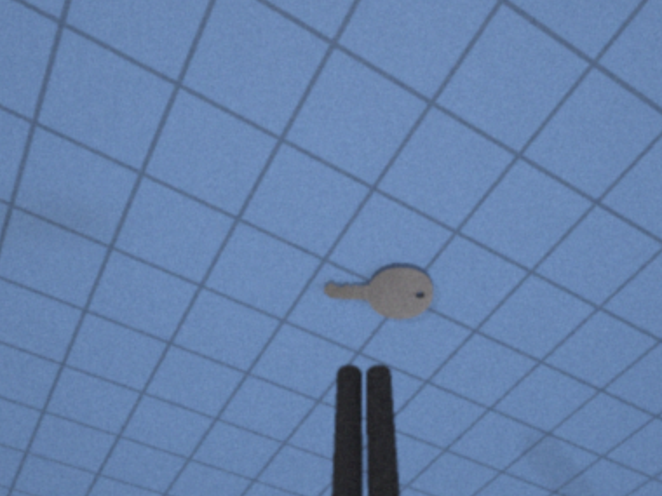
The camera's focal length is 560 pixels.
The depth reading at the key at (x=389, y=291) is 23.2cm.
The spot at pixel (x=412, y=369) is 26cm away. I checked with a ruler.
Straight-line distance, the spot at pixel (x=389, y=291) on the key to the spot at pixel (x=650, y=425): 16.4cm.
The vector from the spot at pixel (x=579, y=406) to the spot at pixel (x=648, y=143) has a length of 14.1cm.
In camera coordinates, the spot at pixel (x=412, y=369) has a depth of 26cm.
